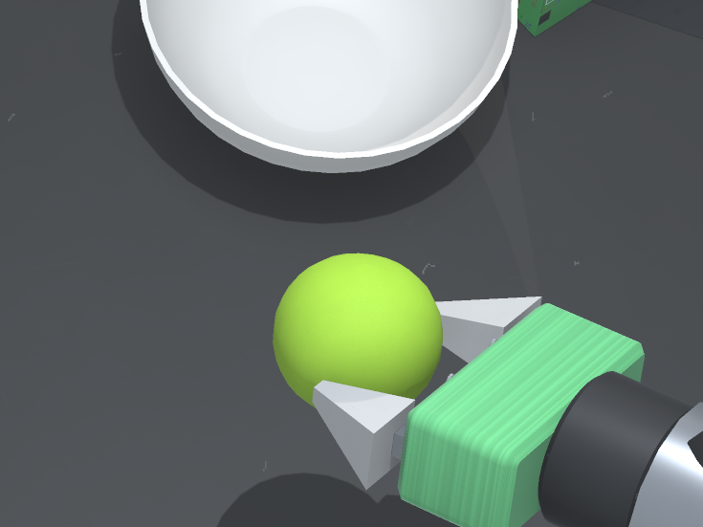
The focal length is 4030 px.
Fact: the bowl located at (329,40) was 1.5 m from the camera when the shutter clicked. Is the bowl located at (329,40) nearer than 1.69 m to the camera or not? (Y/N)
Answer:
Y
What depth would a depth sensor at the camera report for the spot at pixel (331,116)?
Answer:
1.48 m
